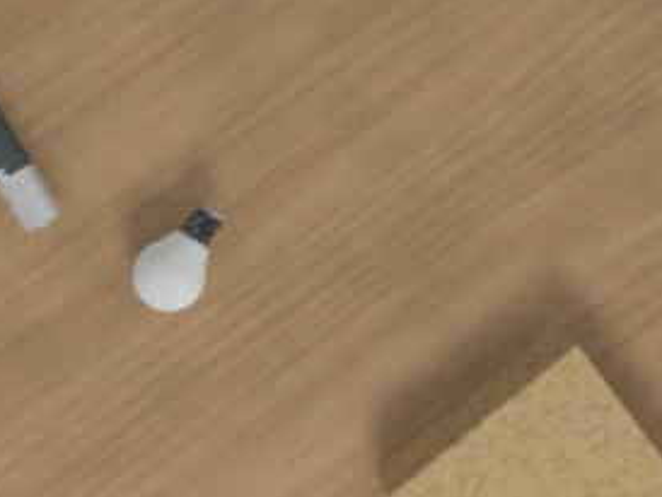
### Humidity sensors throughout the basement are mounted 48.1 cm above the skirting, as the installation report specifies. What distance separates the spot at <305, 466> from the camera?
45.2 cm

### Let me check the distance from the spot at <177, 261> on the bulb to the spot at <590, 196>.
15.2 cm

